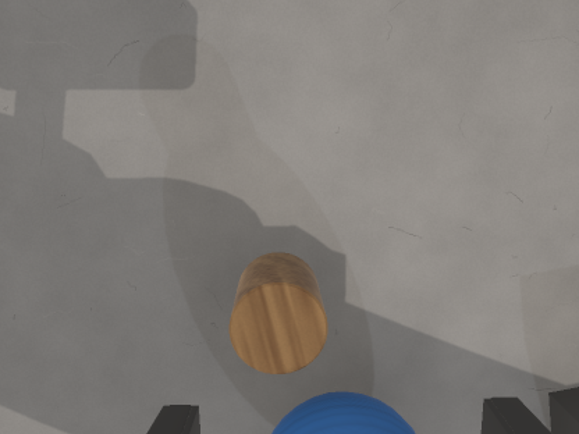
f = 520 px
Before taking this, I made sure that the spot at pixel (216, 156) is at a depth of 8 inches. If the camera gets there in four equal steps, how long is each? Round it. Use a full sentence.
That would be 2 inches.

